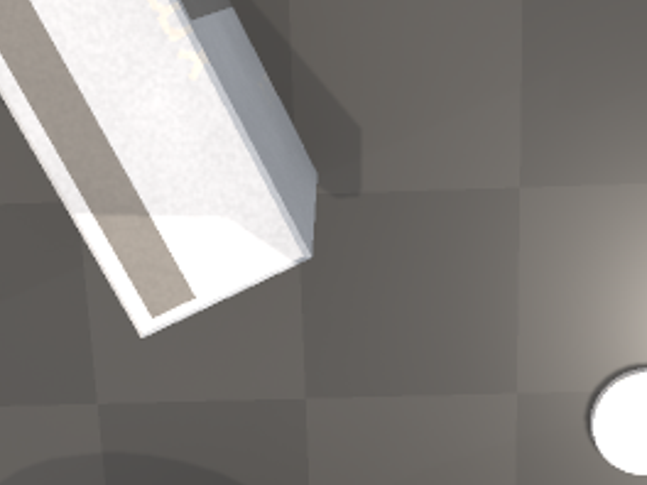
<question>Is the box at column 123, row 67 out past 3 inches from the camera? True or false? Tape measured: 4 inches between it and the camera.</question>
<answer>True</answer>
